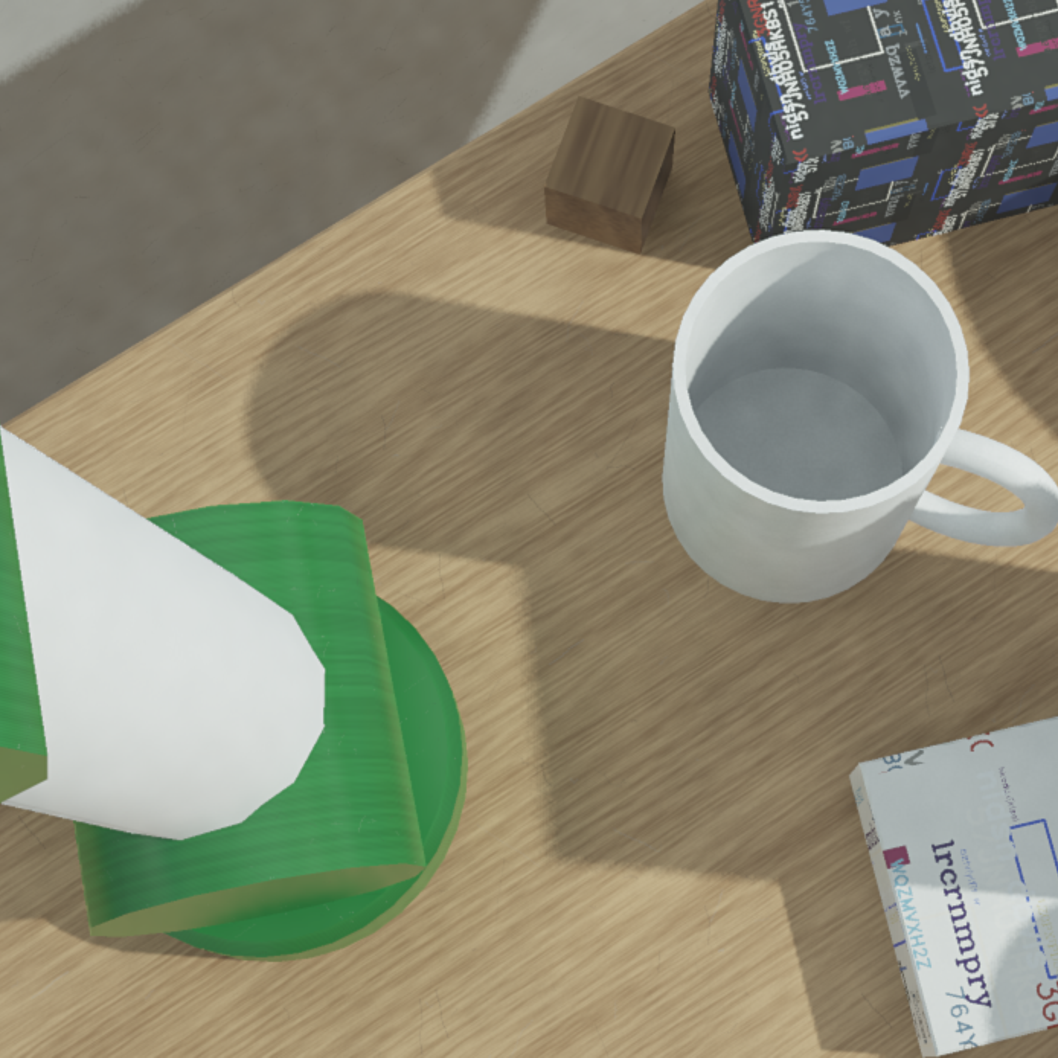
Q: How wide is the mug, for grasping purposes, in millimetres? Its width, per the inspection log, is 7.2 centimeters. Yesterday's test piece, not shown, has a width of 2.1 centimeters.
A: 72 millimeters.
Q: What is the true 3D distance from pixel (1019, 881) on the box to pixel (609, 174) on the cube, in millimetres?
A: 196 millimeters.
